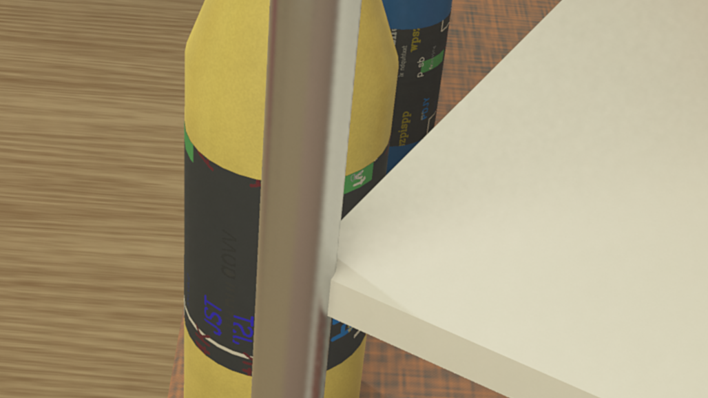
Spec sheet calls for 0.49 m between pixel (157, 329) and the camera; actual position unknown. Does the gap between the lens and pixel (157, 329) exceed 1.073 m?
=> Yes.
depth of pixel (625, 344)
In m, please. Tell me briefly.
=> About 0.205 m from the camera.
